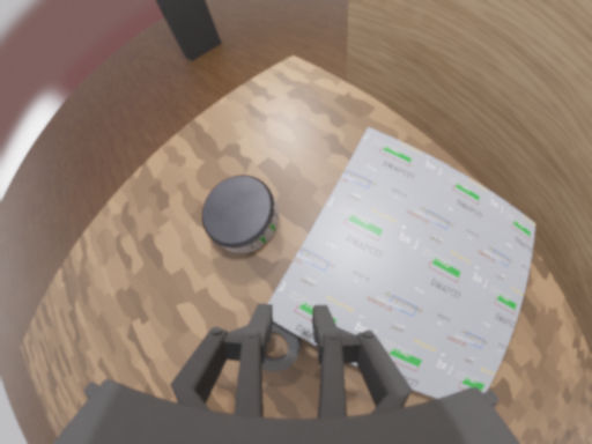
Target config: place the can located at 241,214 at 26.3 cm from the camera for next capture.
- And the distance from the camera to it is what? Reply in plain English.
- Looks like 24 cm.
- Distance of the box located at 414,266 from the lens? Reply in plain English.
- Somewhere near 19.8 cm.
